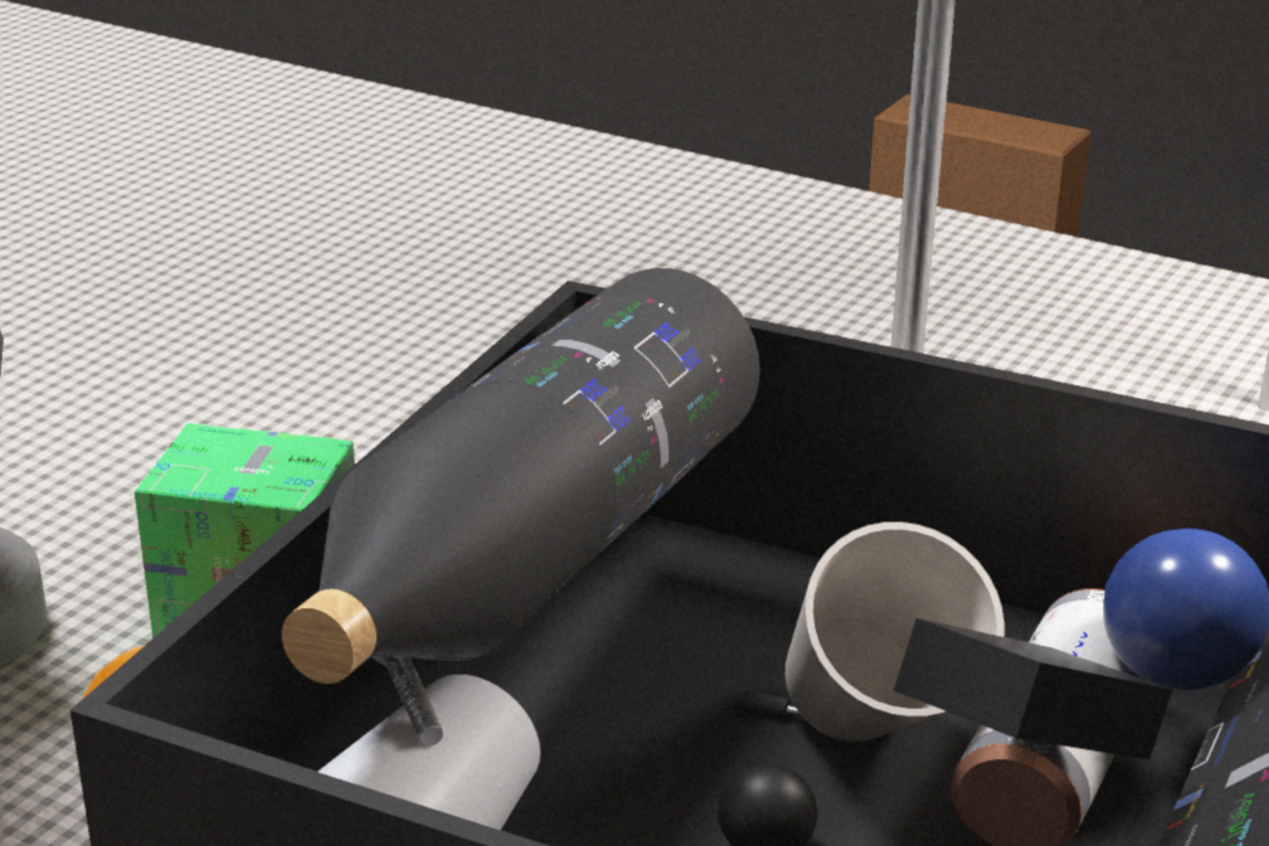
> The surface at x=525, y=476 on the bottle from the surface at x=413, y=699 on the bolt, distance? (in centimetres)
9.7
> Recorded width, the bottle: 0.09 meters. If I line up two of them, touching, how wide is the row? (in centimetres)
18
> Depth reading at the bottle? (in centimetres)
91.3
